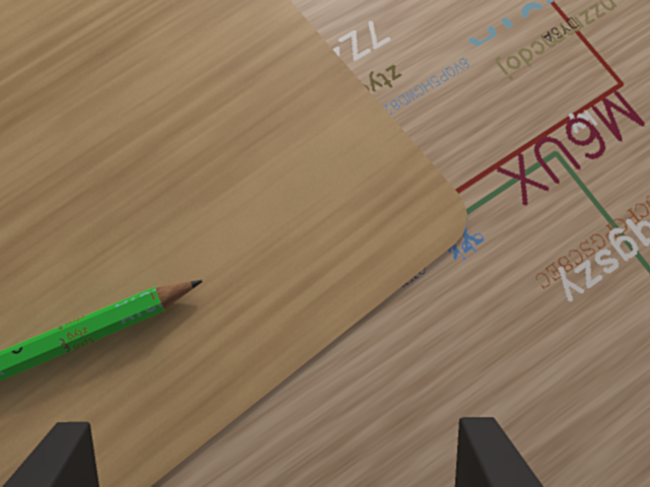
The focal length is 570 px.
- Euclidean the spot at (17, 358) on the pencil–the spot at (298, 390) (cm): 8.6
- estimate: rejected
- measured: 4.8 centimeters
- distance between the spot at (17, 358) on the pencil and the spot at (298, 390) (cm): 4.8
